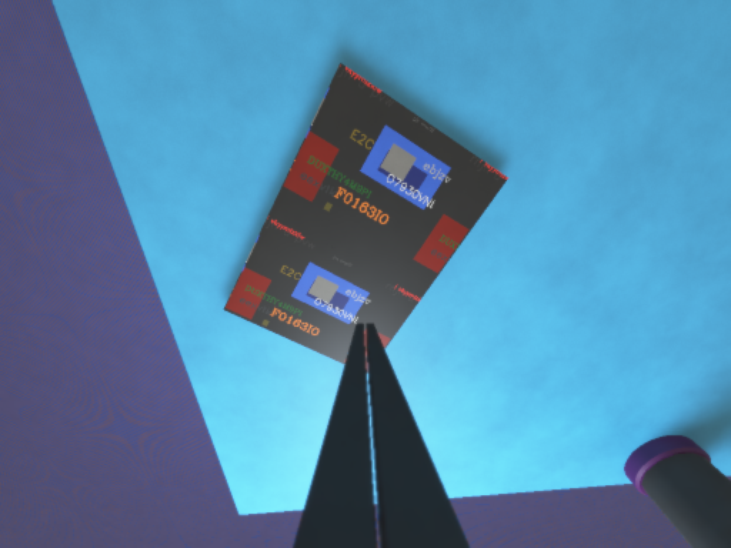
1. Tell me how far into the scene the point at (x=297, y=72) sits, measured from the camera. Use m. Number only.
0.229
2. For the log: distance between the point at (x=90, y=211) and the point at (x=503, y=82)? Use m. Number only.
1.424
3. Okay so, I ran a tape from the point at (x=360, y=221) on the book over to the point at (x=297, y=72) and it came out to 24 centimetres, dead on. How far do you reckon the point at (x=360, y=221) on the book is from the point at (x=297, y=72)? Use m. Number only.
0.24
